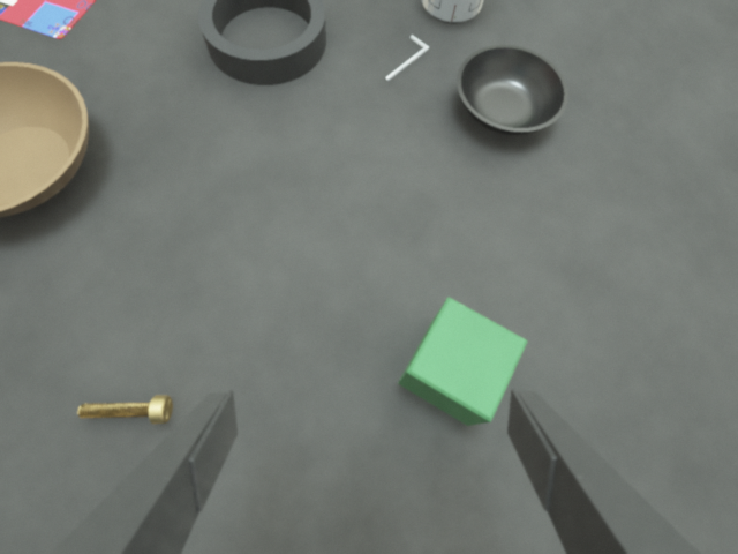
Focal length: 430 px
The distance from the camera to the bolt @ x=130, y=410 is 23.9 centimeters.
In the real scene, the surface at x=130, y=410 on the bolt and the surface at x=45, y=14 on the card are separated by 33.9 centimeters, point to point.
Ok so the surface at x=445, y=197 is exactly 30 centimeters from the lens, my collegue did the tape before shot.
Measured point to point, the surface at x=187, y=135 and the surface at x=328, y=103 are 10.4 centimeters apart.
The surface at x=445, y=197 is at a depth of 30 centimeters.
